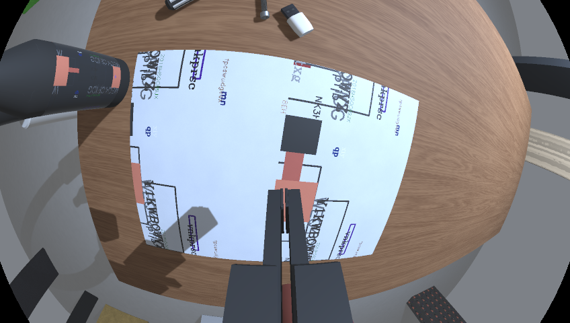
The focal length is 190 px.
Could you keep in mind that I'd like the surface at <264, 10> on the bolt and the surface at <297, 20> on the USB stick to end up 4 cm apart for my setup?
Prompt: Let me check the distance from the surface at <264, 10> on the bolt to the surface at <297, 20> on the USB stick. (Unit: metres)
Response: ~0.029 m

